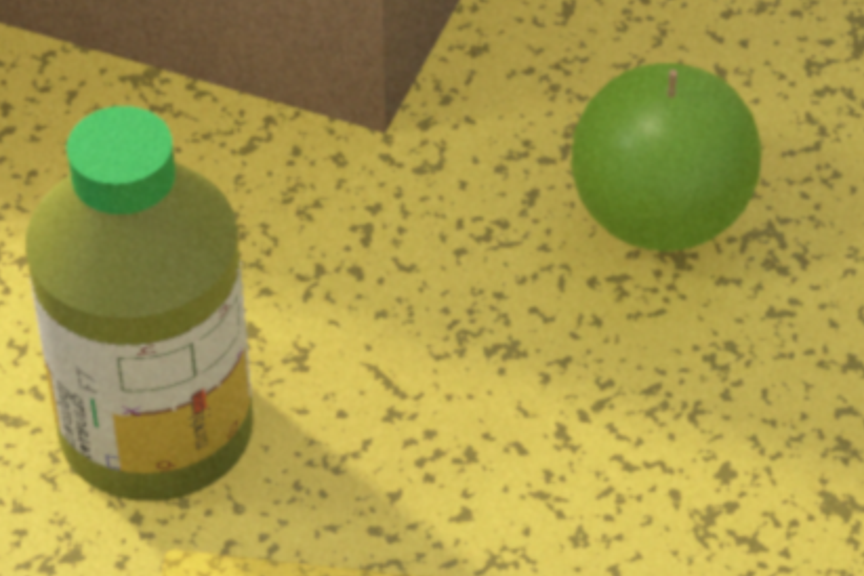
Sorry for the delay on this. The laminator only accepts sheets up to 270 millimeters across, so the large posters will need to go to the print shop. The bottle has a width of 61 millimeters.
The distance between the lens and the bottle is 846 millimeters.
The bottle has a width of 61 millimeters.
